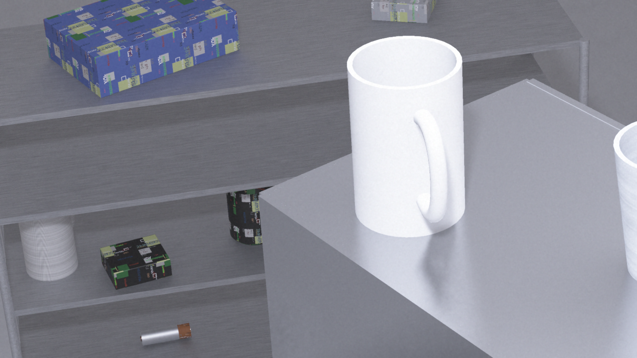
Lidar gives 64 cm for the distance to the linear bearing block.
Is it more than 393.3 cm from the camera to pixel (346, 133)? No
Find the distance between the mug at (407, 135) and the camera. Around 106.4 cm
